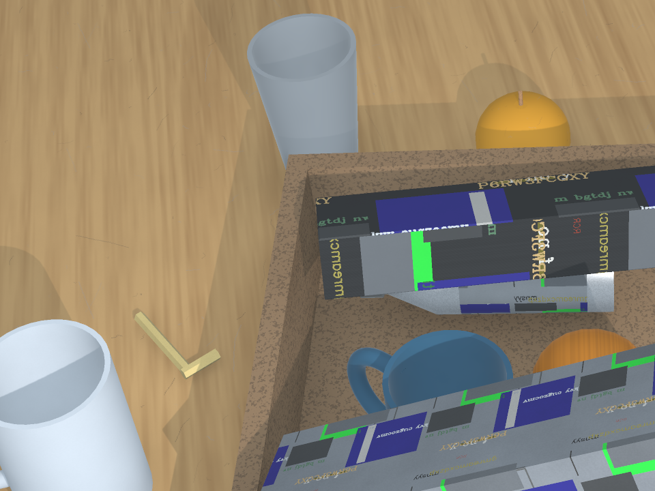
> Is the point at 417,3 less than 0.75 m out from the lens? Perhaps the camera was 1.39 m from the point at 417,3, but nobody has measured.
No.
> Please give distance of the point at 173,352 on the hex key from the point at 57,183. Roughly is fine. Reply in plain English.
Between the point at 173,352 on the hex key and the point at 57,183, the distance is 0.19 m.
